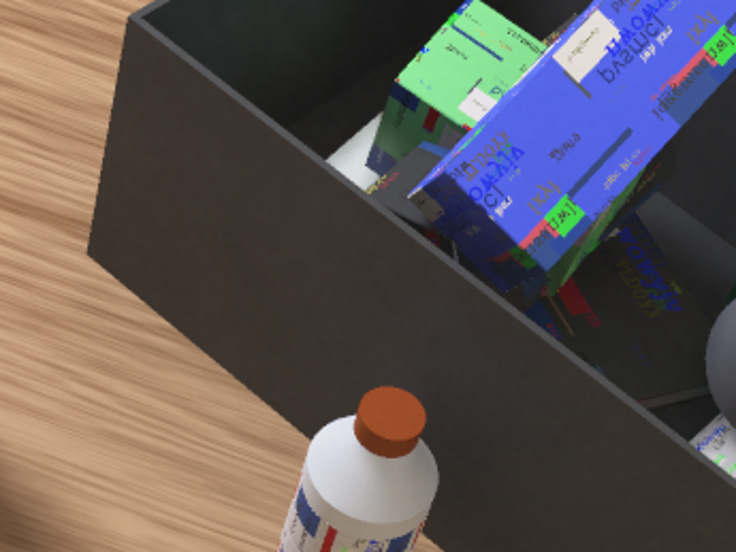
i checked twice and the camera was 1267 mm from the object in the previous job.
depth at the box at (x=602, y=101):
1048 mm.
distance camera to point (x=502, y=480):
1052 mm.
